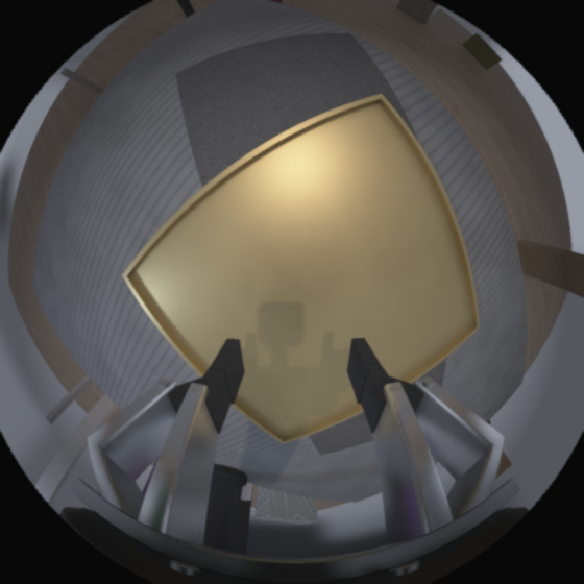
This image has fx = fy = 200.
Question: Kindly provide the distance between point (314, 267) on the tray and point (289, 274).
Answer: 21 mm.

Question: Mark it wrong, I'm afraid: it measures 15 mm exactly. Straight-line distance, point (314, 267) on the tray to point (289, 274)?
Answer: 15 mm.

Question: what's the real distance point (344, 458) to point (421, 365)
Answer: 158 mm.

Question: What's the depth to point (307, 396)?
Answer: 143 mm.

